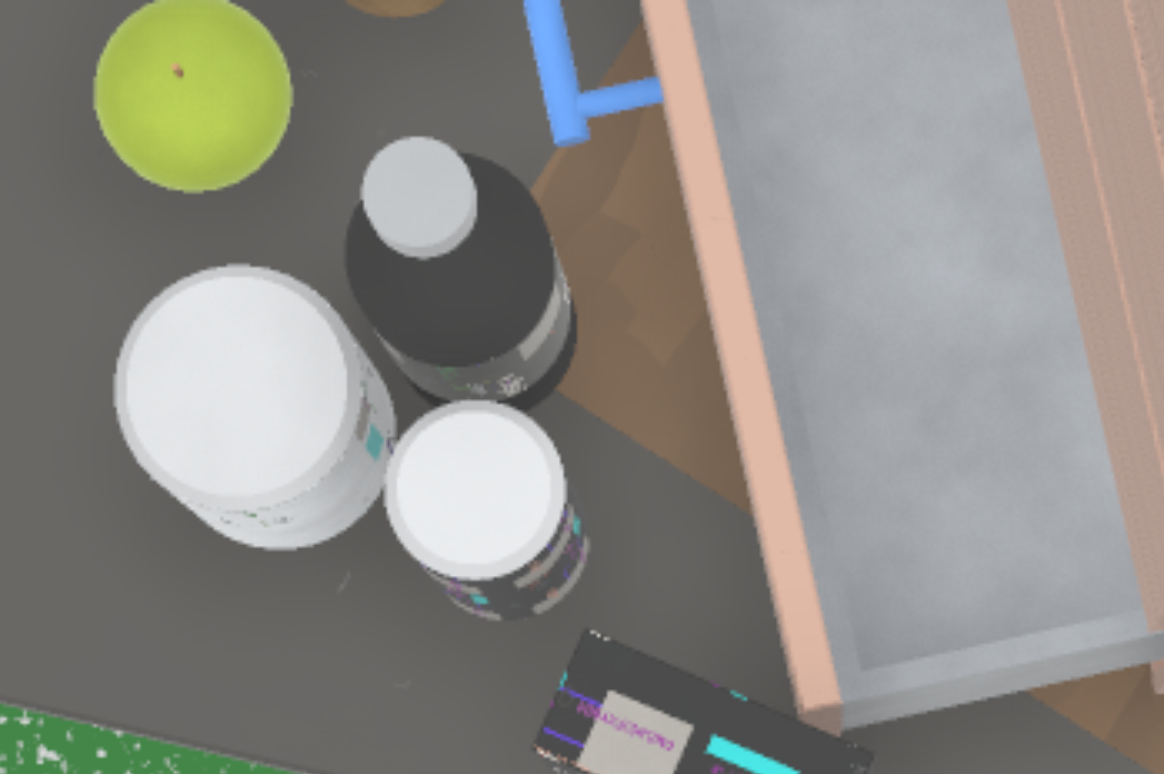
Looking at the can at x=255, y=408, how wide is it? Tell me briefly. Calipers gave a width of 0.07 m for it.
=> 0.07 m wide.
